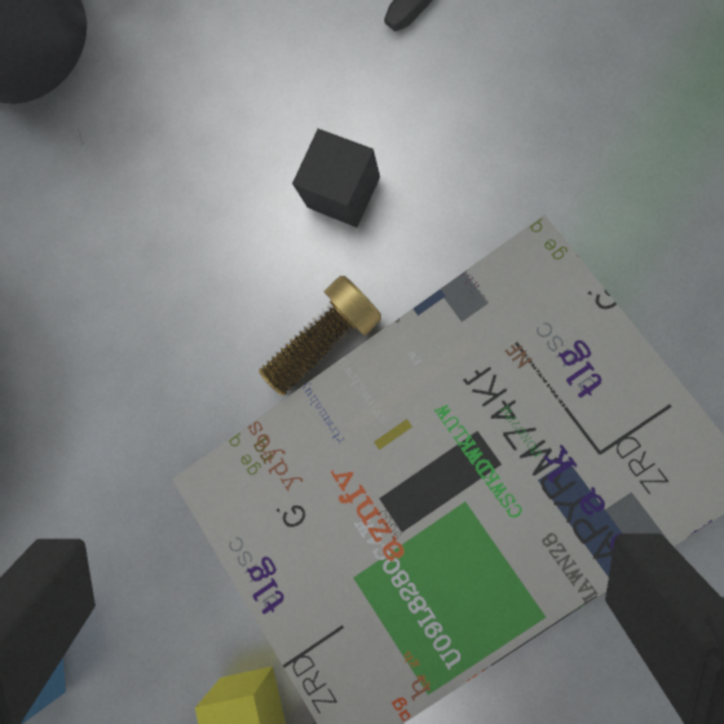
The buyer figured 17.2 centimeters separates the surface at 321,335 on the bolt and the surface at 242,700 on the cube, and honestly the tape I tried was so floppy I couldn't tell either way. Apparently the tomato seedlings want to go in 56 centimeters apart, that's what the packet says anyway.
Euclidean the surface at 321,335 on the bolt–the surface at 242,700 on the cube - 13.8 centimeters
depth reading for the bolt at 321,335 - 20.9 centimeters
